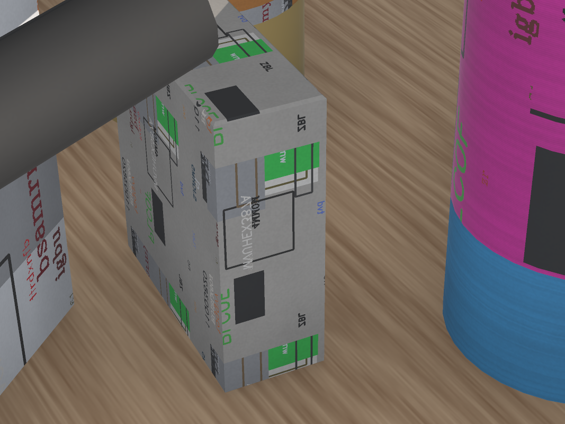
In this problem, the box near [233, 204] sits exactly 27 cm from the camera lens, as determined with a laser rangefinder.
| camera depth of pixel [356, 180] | 36.4 cm. |
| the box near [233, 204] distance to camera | 27 cm. |
